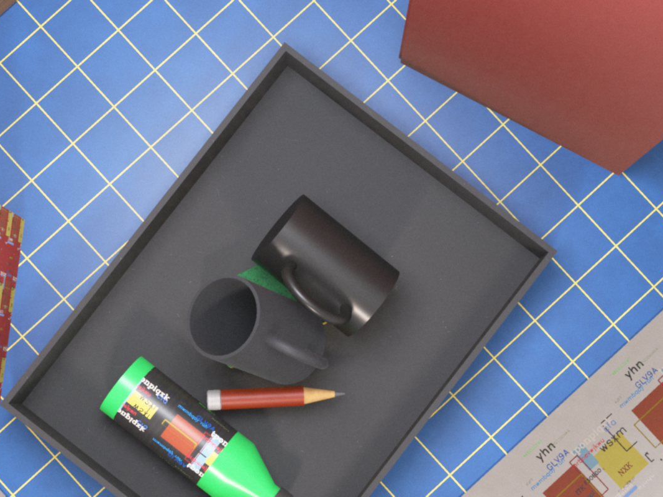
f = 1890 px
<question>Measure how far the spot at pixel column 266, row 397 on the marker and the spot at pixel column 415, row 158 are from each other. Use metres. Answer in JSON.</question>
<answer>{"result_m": 0.25}</answer>
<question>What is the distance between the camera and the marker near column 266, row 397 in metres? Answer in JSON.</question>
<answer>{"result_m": 1.65}</answer>
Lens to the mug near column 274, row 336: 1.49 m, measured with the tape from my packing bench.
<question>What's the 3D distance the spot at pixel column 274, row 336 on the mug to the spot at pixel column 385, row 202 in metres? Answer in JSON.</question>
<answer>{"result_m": 0.21}</answer>
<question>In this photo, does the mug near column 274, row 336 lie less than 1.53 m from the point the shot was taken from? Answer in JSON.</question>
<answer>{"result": true}</answer>
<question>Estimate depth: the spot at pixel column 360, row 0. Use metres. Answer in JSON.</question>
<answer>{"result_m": 1.67}</answer>
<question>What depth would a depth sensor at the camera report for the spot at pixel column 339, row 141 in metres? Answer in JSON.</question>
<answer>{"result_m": 1.65}</answer>
